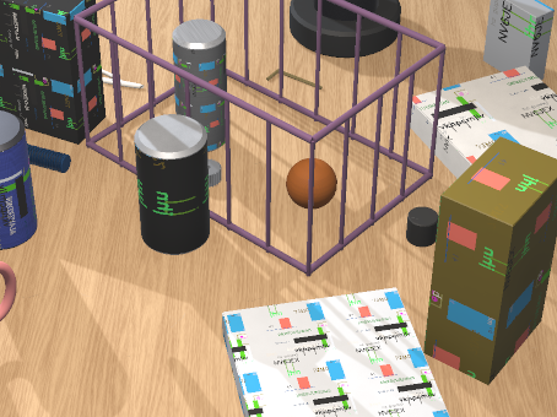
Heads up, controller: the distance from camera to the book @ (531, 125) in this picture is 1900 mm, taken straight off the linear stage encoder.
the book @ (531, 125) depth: 1900 mm
